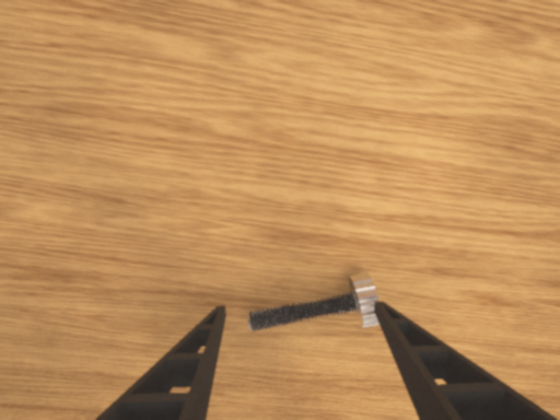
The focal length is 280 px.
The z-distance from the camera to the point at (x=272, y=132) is 13.7 cm.
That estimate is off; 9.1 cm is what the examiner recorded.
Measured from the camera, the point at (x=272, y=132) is 9.1 cm away.
